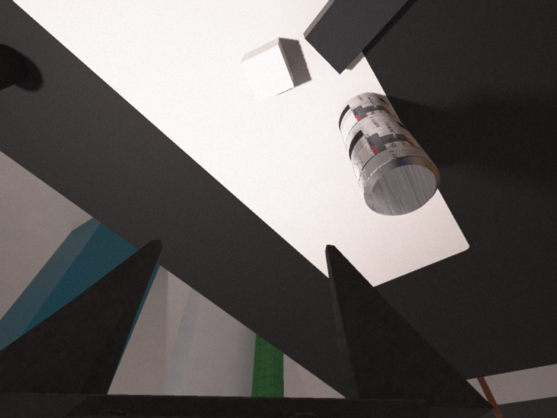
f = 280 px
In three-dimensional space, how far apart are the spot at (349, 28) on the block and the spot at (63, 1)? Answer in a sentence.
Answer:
The distance from the spot at (349, 28) on the block to the spot at (63, 1) is 9.6 inches.
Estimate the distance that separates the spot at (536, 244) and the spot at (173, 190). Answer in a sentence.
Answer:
The Euclidean distance from the spot at (536, 244) to the spot at (173, 190) measures 21.2 inches.
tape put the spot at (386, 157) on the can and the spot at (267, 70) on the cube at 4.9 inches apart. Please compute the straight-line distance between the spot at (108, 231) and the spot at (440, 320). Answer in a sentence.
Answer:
The spot at (108, 231) and the spot at (440, 320) are 50.1 inches apart.
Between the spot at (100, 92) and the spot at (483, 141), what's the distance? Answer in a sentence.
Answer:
The direct distance between the spot at (100, 92) and the spot at (483, 141) works out to 16.1 inches.
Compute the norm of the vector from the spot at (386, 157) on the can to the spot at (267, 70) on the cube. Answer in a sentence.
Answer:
From the spot at (386, 157) on the can to the spot at (267, 70) on the cube it is 4.9 inches.
